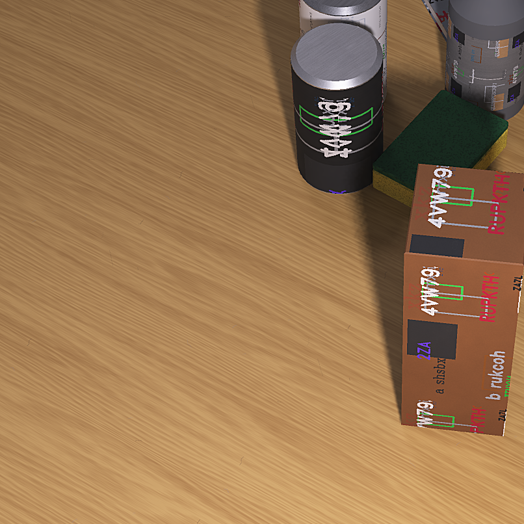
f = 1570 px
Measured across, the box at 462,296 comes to 2.7 inches.
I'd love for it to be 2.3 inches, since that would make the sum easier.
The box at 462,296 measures 2.7 inches across.
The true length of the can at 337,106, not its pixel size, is 5.2 inches.
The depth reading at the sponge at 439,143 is 46.8 inches.
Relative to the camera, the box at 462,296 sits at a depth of 37.3 inches.
